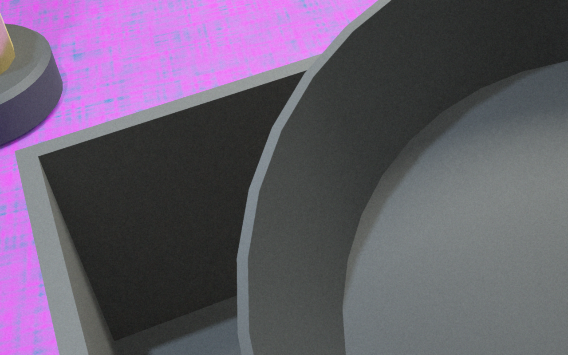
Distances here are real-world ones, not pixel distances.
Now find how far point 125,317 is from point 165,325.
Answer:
2.1 cm
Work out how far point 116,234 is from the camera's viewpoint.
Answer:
35.3 cm
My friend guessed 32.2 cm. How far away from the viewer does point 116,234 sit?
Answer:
35.3 cm
